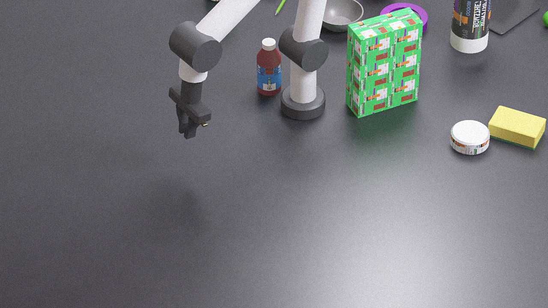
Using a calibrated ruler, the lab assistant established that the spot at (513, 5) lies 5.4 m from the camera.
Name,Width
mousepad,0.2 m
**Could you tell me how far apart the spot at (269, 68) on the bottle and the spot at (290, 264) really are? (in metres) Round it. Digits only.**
0.8

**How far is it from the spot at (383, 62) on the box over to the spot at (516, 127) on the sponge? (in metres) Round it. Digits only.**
0.4

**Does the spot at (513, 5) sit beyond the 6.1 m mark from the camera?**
no

